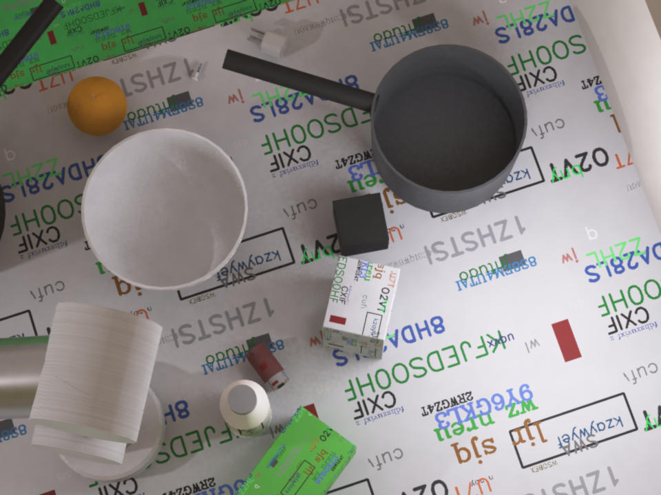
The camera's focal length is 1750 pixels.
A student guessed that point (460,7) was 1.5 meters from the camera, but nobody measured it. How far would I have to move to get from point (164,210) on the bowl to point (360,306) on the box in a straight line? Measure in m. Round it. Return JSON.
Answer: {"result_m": 0.3}
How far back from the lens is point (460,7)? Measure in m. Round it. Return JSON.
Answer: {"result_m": 2}
